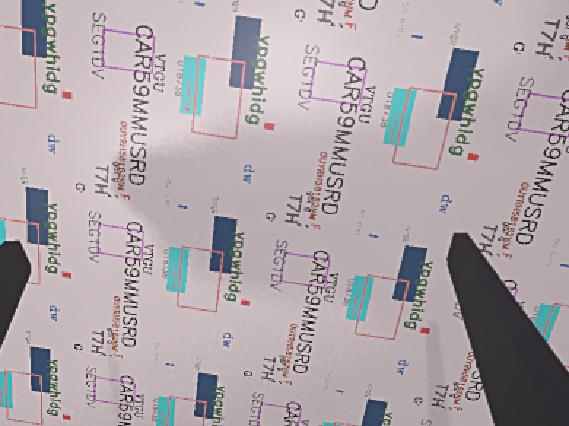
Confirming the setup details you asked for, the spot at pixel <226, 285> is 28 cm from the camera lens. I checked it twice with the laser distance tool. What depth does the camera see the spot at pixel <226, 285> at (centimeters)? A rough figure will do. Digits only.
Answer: 28
